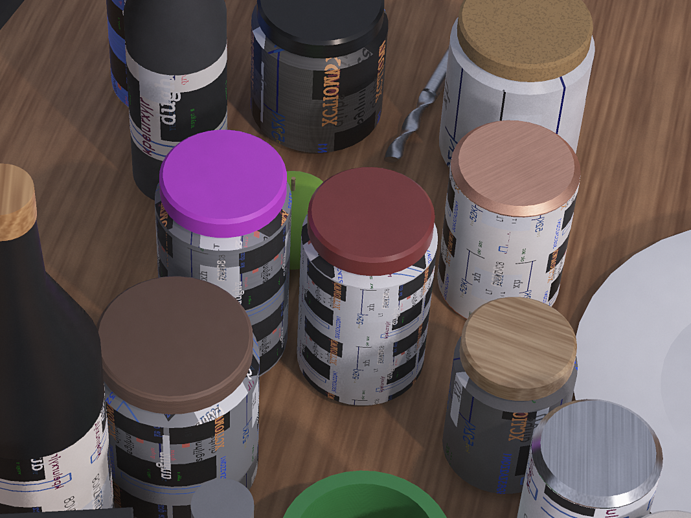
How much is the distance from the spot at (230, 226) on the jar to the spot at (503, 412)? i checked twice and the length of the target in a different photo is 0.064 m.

0.175 m

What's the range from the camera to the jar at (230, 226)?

1.084 m

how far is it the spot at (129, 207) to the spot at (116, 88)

0.093 m

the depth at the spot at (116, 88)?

1.328 m

